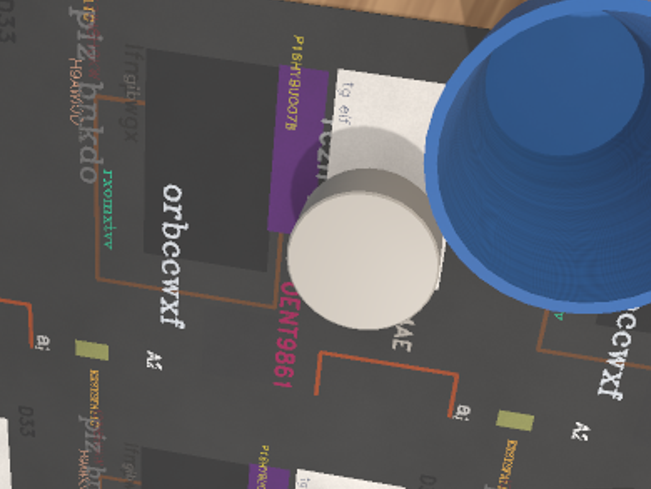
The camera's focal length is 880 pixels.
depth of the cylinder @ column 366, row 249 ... 26.8 cm.
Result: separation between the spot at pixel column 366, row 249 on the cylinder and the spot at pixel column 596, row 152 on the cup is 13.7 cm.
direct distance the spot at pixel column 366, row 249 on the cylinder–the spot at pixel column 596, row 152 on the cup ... 13.7 cm.
